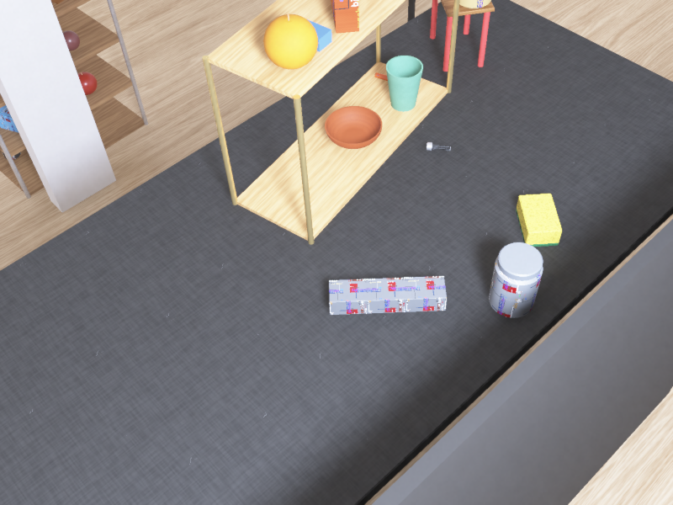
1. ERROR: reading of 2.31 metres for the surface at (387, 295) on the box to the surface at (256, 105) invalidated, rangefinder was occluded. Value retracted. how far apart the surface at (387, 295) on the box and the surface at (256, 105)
about 1.95 metres
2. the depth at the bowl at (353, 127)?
about 1.54 metres
